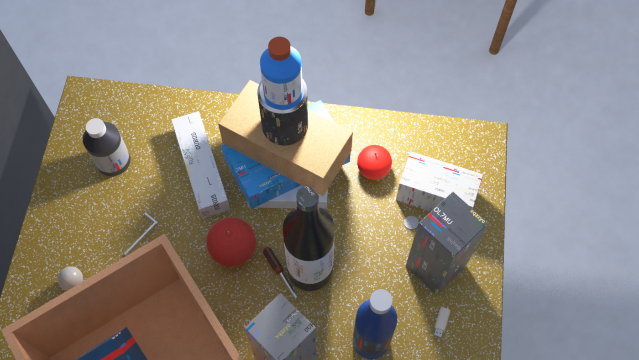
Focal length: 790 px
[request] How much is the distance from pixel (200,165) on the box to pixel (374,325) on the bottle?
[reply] About 43.9 centimetres.
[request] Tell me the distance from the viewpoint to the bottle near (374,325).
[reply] About 110.4 centimetres.
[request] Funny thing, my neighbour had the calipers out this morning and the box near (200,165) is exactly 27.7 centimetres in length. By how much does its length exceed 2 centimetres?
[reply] 25.7 centimetres.
